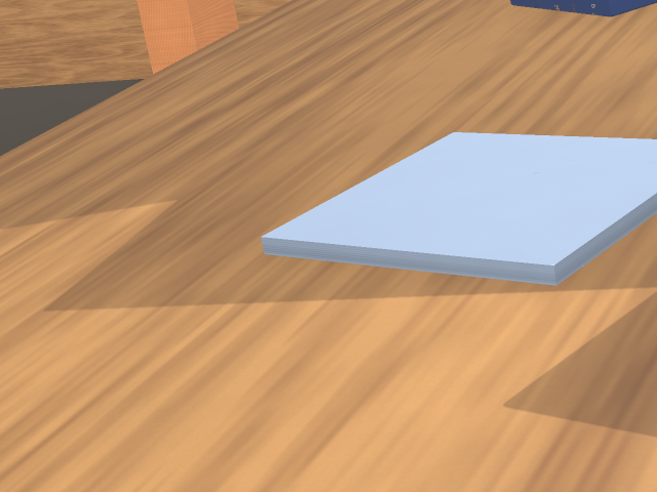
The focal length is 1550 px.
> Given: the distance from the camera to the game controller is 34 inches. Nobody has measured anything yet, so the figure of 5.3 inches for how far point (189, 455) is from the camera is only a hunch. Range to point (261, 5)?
That's 179.7 inches.
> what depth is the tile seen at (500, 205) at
Somewhere near 17.6 inches.
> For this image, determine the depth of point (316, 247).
17.5 inches or so.
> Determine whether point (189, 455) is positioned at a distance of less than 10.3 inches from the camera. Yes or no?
no
